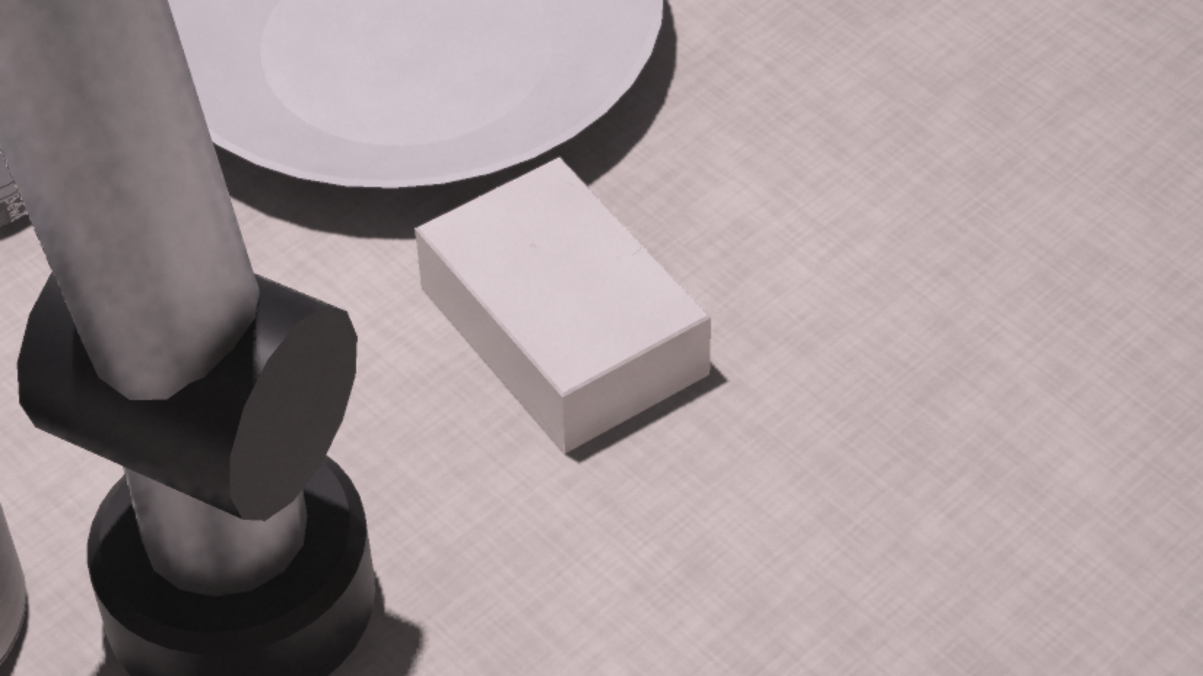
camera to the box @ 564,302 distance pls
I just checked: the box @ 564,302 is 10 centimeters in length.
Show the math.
Actual size ≈ 10.0 cm (as stated)
Edge pixels: (477, 199), (653, 404)
Apparent size = sqrt((653 - 477)^2 + (404 - 199)^2) = 270 px
Focal length ≈ 2590 px
Depth = focal length * actual size / apparent size = 2590 * 10.0 / 270 = 95.9 cm
